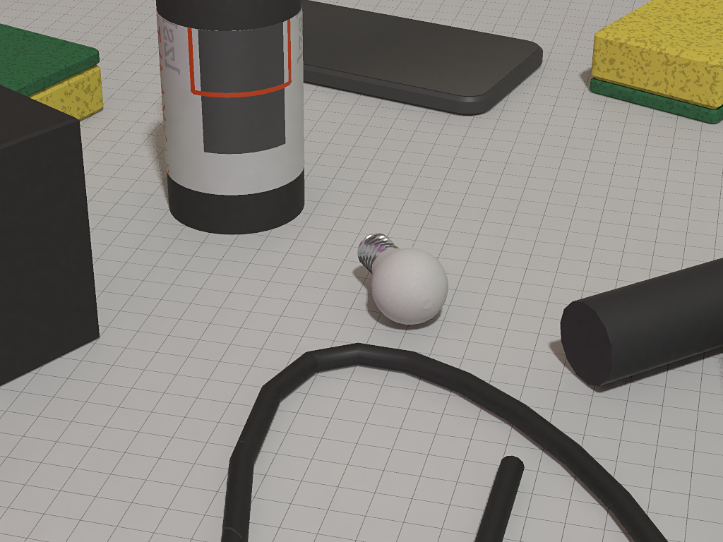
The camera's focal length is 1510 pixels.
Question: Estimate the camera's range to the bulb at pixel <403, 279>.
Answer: about 17.5in

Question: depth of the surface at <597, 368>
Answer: about 16.7in

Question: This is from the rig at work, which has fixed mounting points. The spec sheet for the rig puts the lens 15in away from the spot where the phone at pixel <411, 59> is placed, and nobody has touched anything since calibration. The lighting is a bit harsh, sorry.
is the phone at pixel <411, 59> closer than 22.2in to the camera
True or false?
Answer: true

